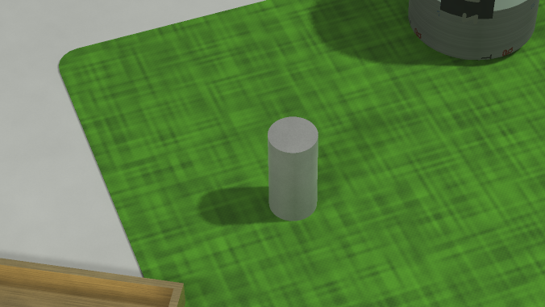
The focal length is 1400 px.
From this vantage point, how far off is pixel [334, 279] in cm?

Roughly 80.8 cm.

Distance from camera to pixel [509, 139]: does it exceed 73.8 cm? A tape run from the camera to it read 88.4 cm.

Yes.

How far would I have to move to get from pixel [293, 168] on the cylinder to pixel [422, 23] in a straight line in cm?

Roughly 17.8 cm.

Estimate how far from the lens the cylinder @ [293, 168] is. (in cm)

Roughly 80.6 cm.

